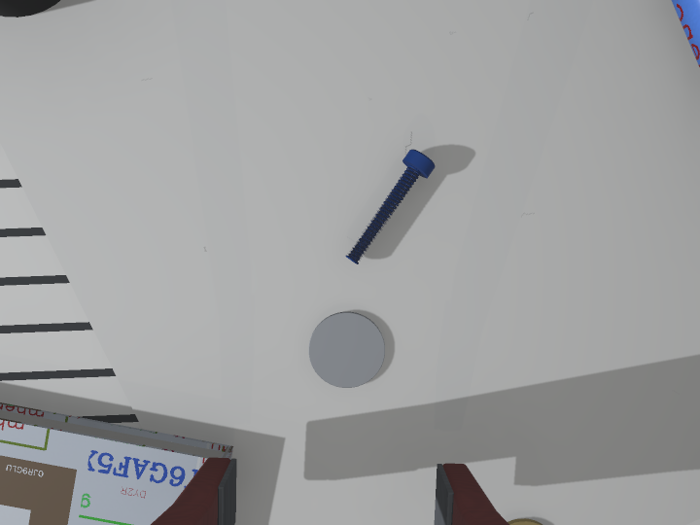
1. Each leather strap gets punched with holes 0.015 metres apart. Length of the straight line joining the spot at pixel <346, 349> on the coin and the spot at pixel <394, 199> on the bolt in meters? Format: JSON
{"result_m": 0.05}
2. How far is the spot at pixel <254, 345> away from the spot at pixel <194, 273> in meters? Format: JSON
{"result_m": 0.03}
